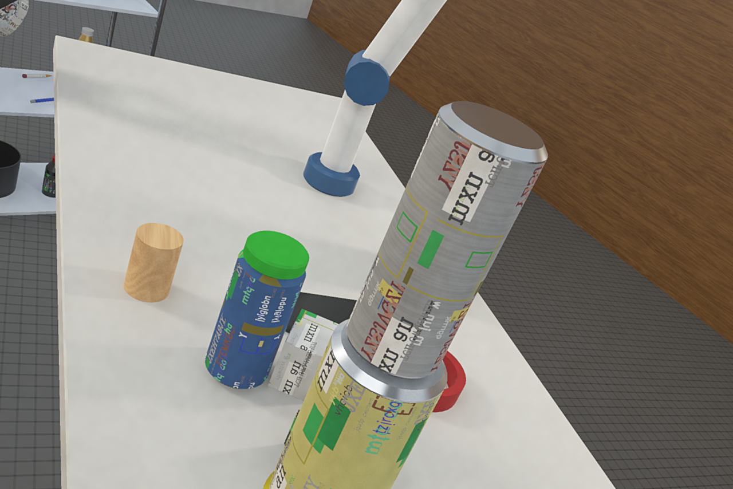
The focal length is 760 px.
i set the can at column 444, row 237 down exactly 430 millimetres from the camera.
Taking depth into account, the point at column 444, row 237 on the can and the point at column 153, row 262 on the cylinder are 624 millimetres apart.
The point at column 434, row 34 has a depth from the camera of 4987 millimetres.
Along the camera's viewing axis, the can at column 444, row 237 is 430 millimetres out.
